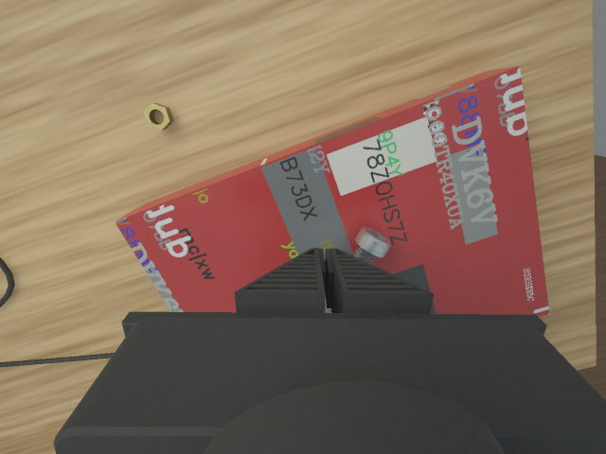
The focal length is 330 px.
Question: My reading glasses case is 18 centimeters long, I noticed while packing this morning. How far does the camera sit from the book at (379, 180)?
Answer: 17.6 centimeters.

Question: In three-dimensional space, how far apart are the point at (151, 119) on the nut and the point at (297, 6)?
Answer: 10 centimeters.

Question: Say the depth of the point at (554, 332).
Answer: 25.1 centimeters.

